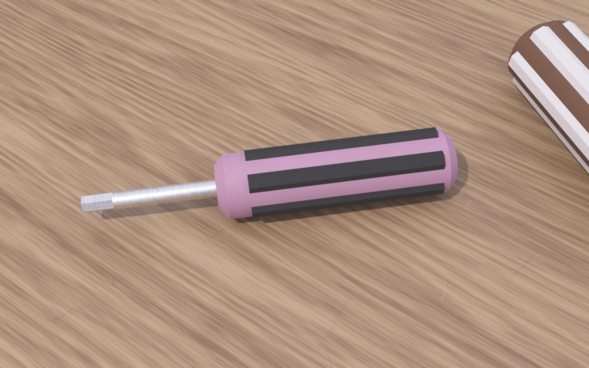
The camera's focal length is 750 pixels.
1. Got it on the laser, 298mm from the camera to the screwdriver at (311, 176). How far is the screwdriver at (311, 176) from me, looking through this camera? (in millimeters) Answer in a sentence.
The range from the camera to the screwdriver at (311, 176) is 298mm.
